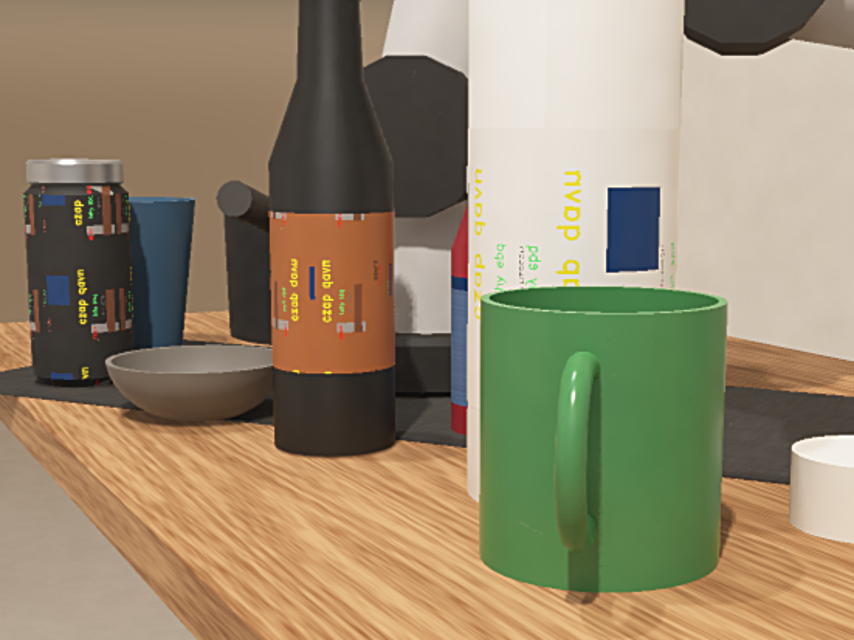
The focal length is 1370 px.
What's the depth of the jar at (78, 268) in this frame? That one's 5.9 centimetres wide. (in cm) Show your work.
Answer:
True size = 5.9 cm (as stated)
Edges: (28, 274), (130, 270)
Size in the image = sqrt((130 - 28)^2 + (274 - 270)^2) = 102 px
Depth = focal length * true size / size in the image = 1370 * 5.9 / 102 = 79.2 cm
